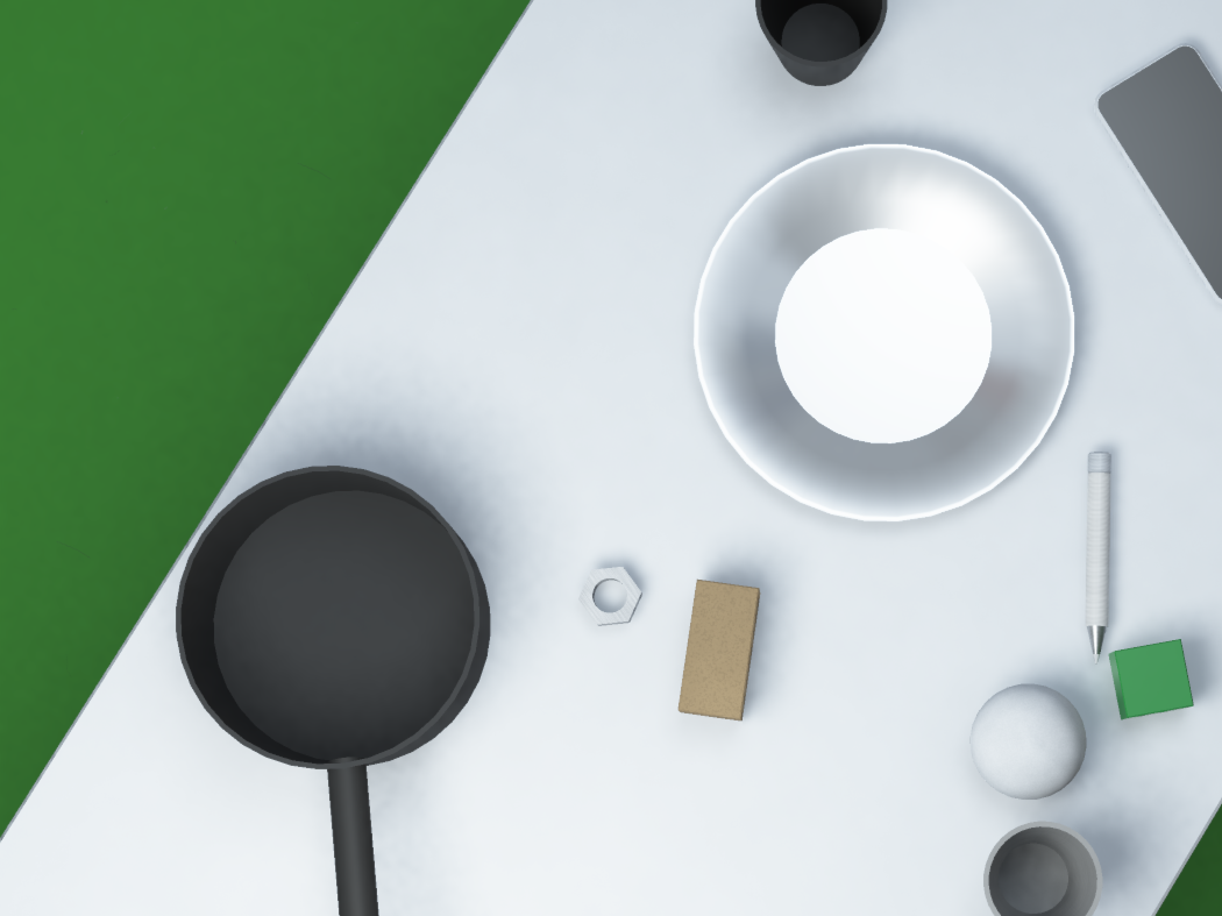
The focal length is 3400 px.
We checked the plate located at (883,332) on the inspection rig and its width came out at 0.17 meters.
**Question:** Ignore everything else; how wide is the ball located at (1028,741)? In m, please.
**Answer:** 0.05 meters

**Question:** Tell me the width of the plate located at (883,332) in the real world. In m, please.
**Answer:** 0.17 meters

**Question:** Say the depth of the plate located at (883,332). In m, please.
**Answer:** 1.53 meters

